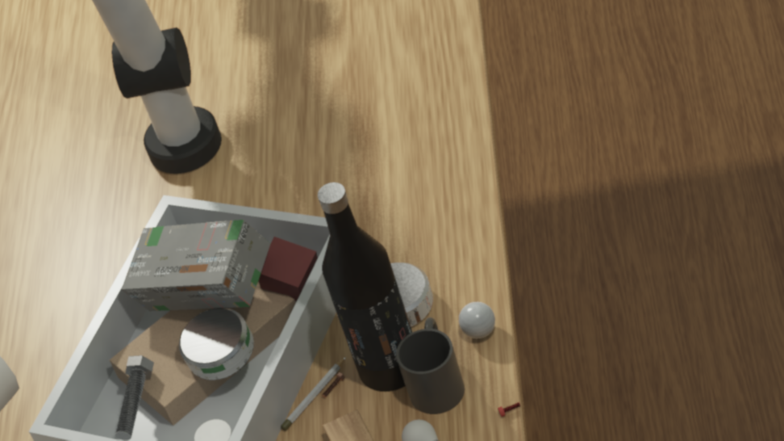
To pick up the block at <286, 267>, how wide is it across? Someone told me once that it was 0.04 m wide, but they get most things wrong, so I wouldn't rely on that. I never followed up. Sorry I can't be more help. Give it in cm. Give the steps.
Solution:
Distance ≈ 229.1 cm
Edge pixels: (265, 261), (308, 276)
Size in pixels = √((308 − 265)² + (276 − 261)²) = 46 px
Focal length ≈ 1900 px
Physical size = distance × size in pixels / focal length = 229.1 × 46 / 1900 = 5.5 cm
